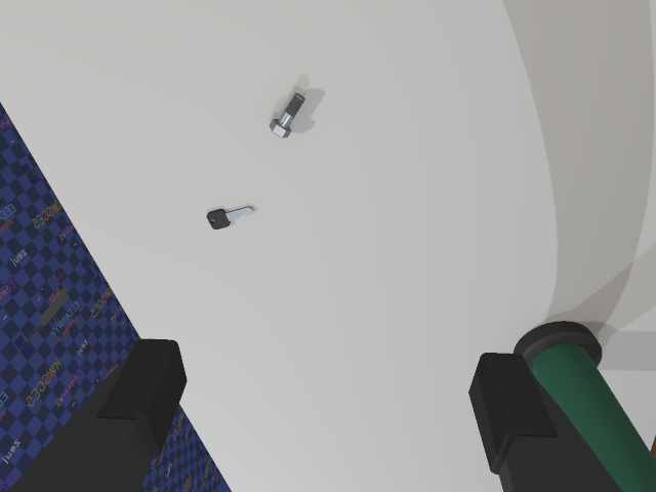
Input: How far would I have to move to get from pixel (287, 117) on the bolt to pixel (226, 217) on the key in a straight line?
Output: 5 inches.
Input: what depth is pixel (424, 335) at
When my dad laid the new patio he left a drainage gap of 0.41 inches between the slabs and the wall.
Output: 19 inches.
